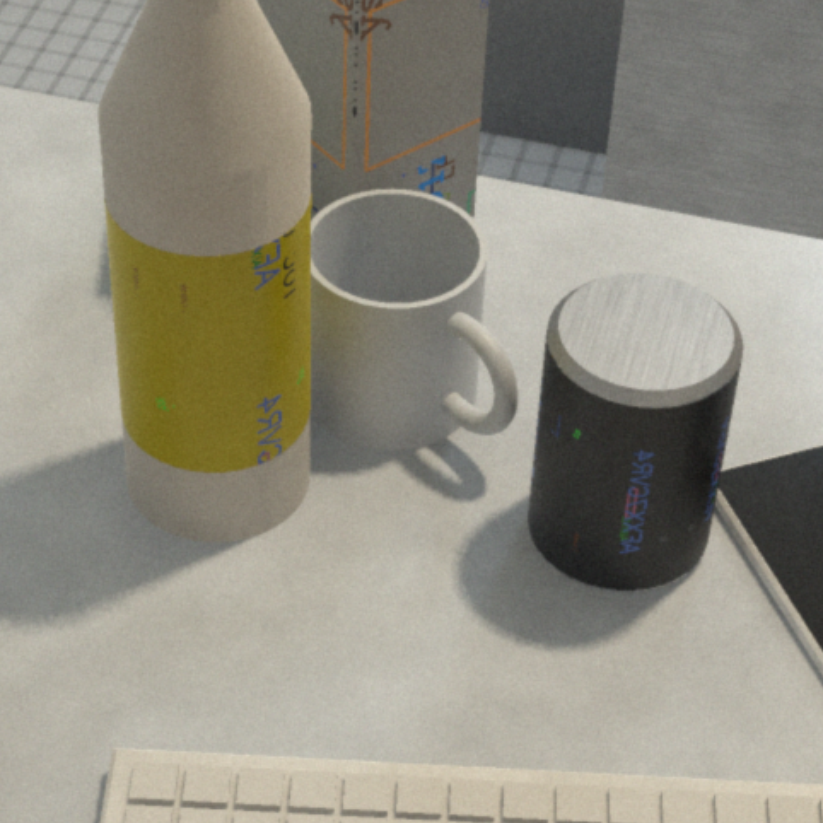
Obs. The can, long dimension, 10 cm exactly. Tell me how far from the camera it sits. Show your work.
True size = 10.0 cm (given)
Endpoints: (603, 589), (656, 274)
Size in the image = √((656 - 603)² + (589 - 274)²) = 319 px
Focal length ≈ 2270 px
Depth = focal length · true size / size in the image = 2270 · 10.0 / 319 = 71.2 cm
